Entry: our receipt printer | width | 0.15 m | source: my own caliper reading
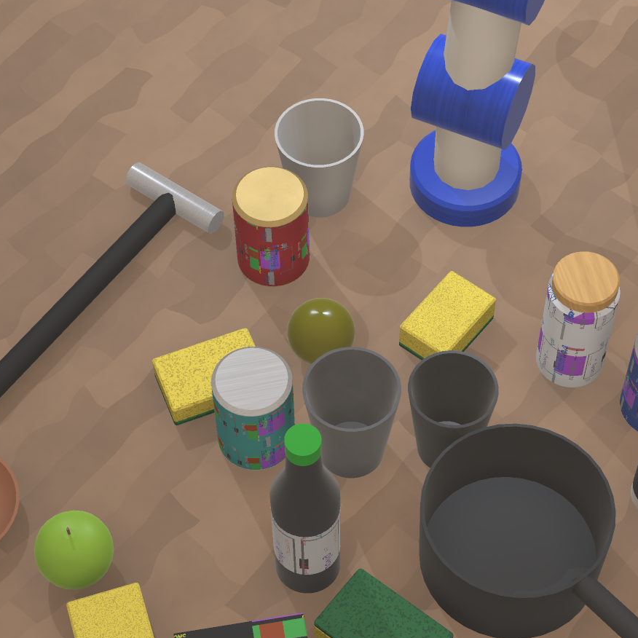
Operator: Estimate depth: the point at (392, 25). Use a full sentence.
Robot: The distance from the camera to the point at (392, 25) is 1.94 m.
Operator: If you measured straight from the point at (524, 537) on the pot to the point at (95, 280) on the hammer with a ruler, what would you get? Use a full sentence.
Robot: The straight-line distance between the point at (524, 537) on the pot and the point at (95, 280) on the hammer is 0.5 m.
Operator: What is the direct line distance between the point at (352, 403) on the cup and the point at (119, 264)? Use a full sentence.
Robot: In the real scene, the point at (352, 403) on the cup and the point at (119, 264) are separated by 0.29 m, point to point.
